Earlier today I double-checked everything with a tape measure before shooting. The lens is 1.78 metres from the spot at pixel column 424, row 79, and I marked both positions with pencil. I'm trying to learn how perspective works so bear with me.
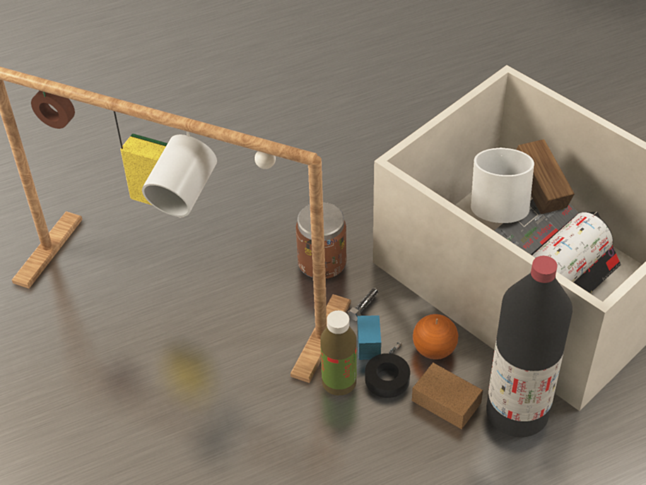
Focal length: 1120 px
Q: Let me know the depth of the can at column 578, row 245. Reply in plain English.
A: The camera is 1.34 metres from the can at column 578, row 245.
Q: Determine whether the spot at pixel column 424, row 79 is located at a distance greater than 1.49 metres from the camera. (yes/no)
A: Yes.
